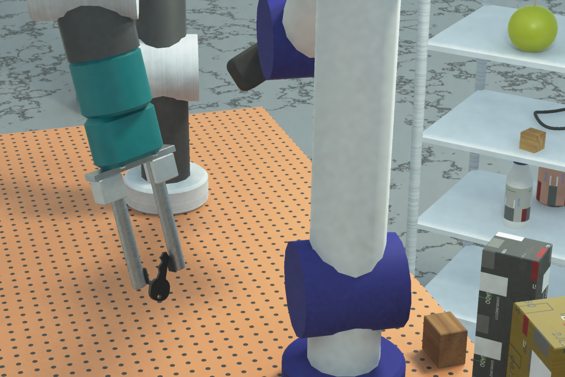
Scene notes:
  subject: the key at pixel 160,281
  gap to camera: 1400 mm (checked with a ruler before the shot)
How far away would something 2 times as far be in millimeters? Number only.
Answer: 2800
